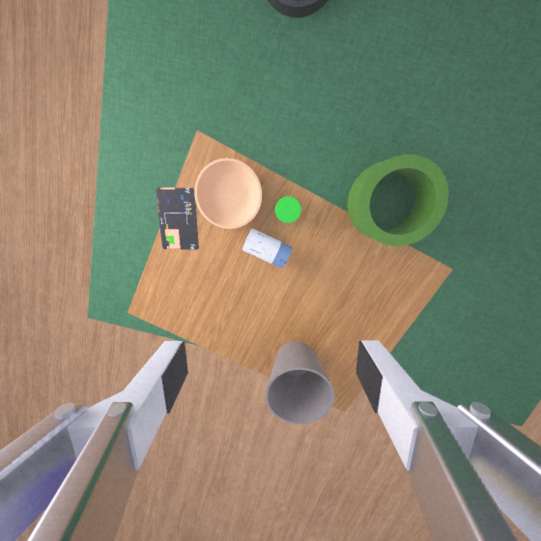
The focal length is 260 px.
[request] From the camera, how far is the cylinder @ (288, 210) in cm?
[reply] 33.2
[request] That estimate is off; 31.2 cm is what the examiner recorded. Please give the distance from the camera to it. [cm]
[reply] 31.2
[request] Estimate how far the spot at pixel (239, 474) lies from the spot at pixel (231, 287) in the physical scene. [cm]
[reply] 182
